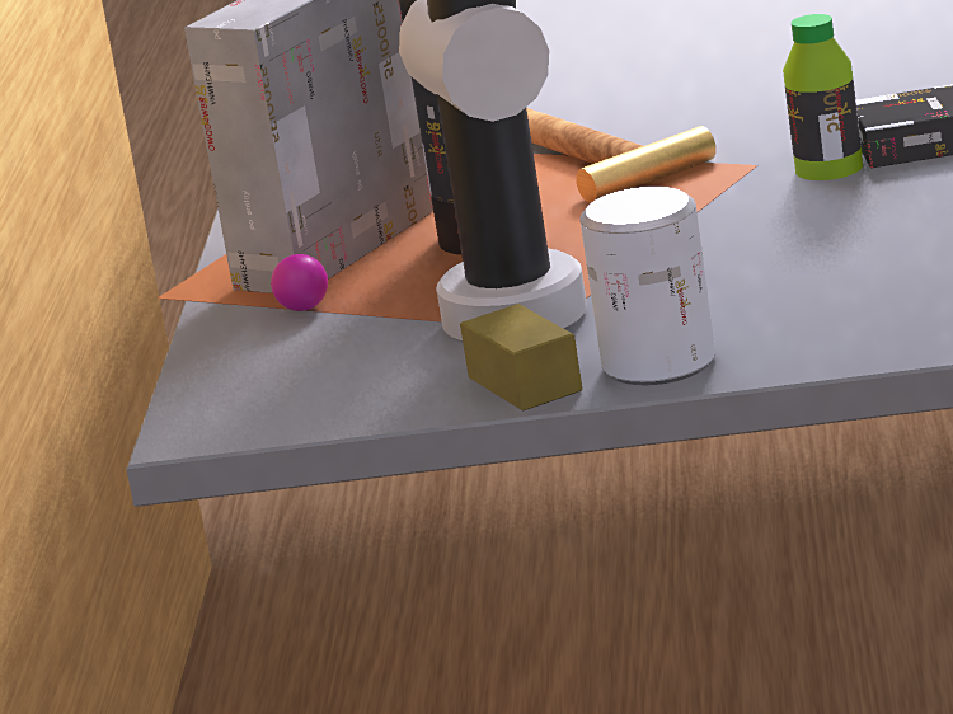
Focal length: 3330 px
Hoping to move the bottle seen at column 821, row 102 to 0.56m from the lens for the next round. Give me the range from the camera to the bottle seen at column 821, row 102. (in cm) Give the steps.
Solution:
Physical size ≈ 5.0 cm
Opposite edges: (786, 101), (854, 92)
Size in the image = √((854 - 786)² + (101 - 92)²) = 69 px
Distance = focal length · physical size / size in the image = 3330 · 5.0 / 69 = 241.3 cm
